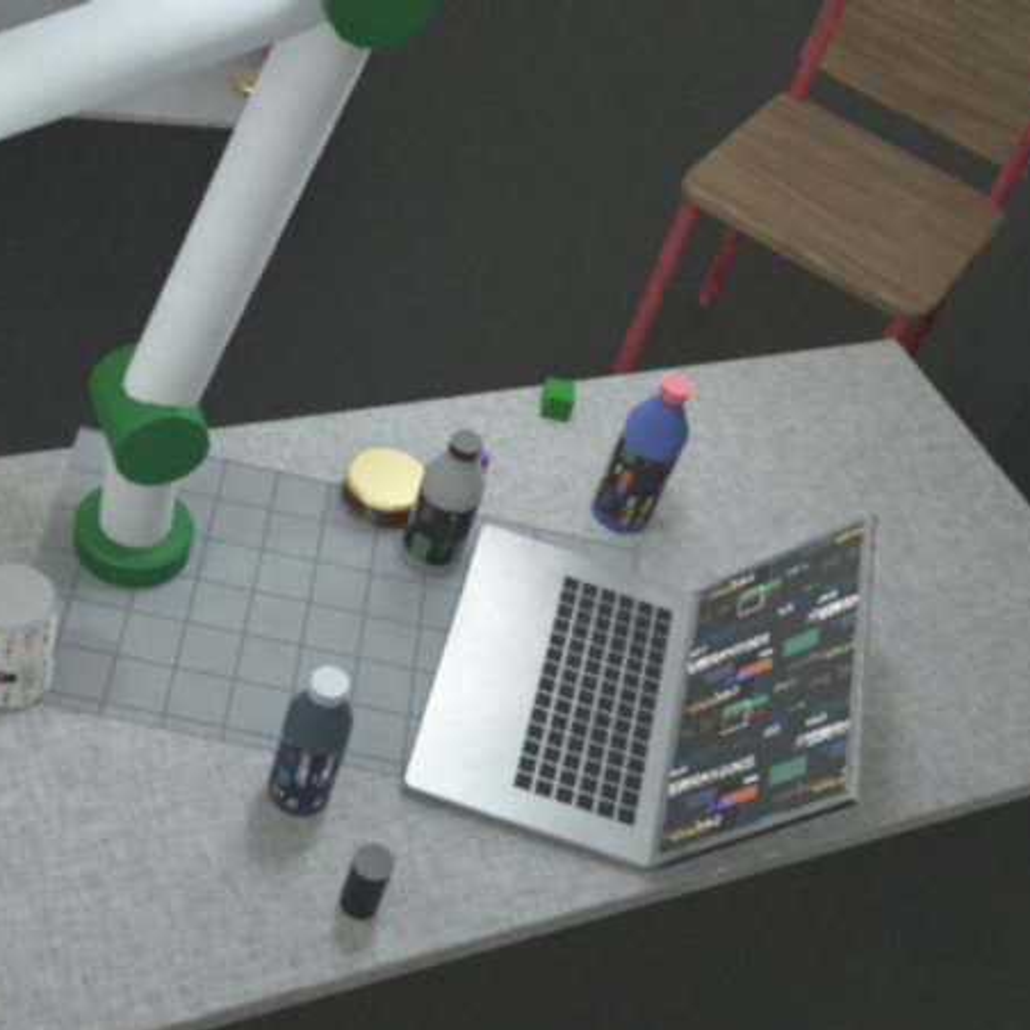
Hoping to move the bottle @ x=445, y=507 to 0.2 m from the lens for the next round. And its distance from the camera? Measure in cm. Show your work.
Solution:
True span: about 5.5 cm
Opposite edges: (419, 493), (475, 512)
Span in pixels = sqrt((475 - 419)^2 + (512 - 493)^2) = 59 px
Focal length: about 1640 px
Depth = focal length * true span / span in pixels = 1640 * 5.5 / 59 = 152.9 cm
